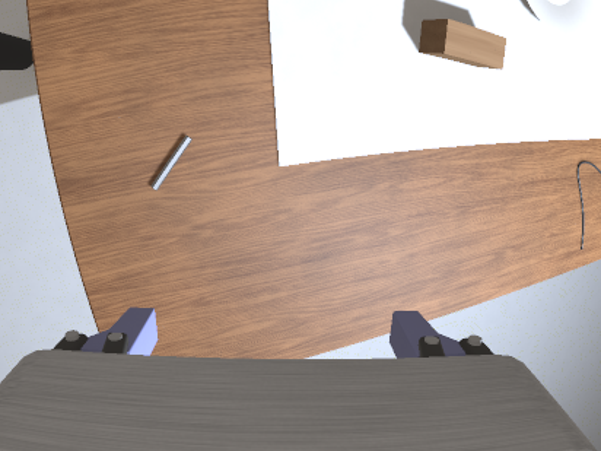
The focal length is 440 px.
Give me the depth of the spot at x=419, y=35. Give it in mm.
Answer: Approximately 425mm.
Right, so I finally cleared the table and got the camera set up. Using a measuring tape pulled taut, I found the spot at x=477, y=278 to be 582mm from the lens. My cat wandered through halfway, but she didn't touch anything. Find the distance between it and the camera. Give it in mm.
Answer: 582mm.
